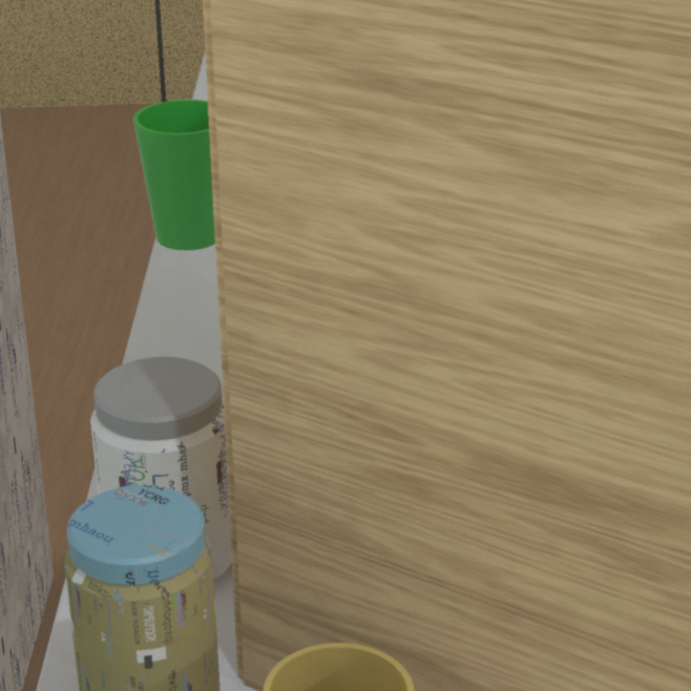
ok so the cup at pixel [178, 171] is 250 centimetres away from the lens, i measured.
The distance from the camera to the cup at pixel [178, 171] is 250 centimetres.
